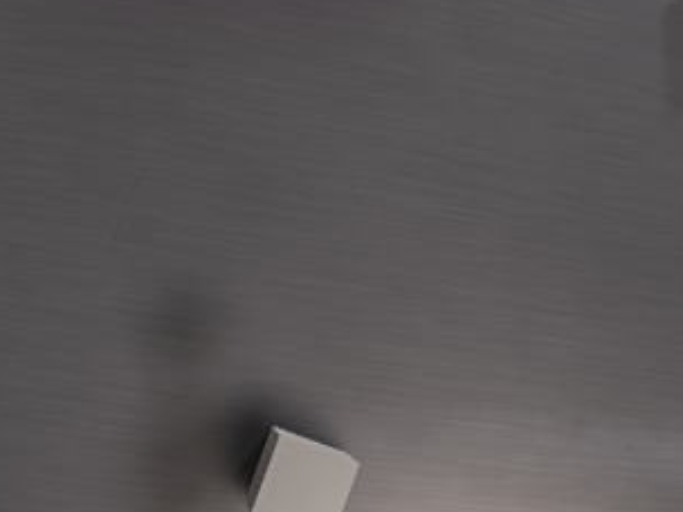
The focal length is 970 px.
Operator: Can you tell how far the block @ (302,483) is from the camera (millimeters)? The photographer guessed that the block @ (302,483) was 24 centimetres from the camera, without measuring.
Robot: 256 millimeters
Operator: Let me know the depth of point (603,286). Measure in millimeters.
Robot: 297 millimeters
